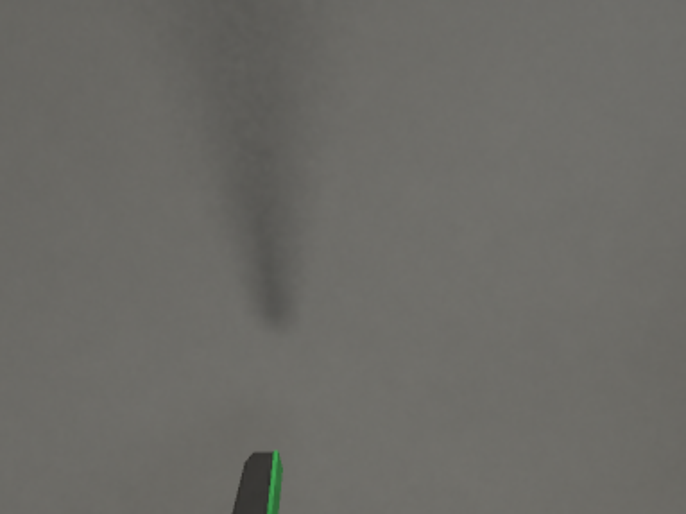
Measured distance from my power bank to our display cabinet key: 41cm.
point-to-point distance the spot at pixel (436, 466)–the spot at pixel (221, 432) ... 3.4cm
